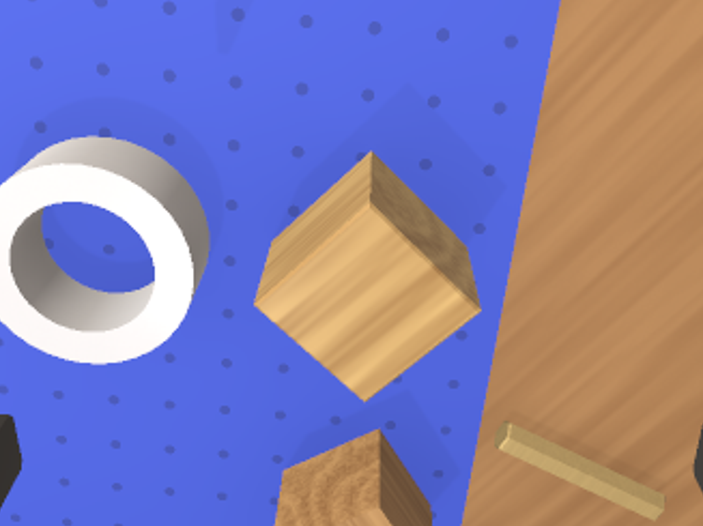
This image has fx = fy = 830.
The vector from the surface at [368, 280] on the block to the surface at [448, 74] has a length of 2in.
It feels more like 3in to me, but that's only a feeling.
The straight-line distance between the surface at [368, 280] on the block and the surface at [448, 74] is 2in.
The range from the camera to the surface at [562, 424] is 9in.
